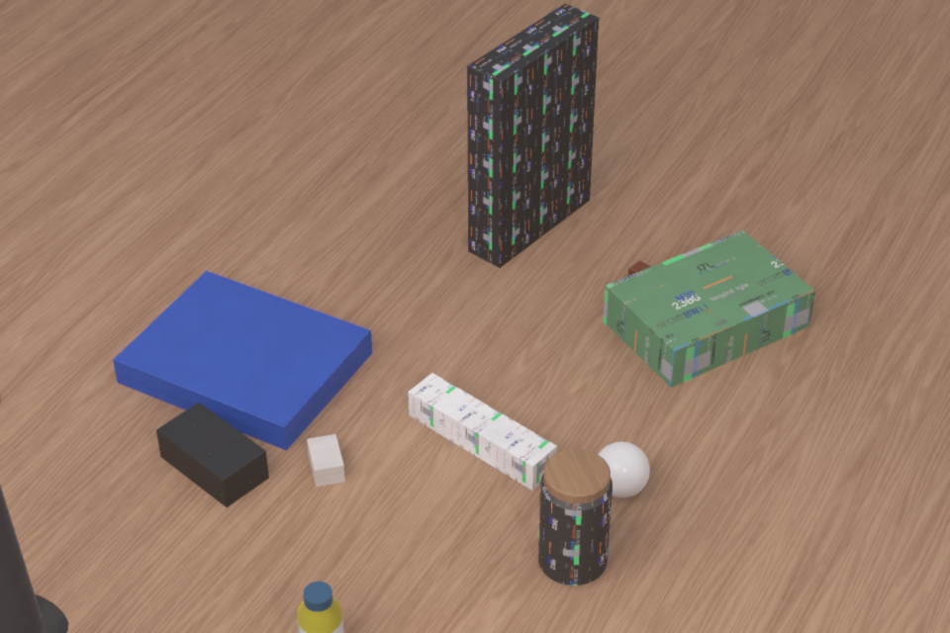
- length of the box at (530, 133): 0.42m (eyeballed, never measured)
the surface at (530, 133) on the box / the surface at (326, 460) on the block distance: 0.53m
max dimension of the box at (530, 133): 0.31m
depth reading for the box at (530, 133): 2.23m
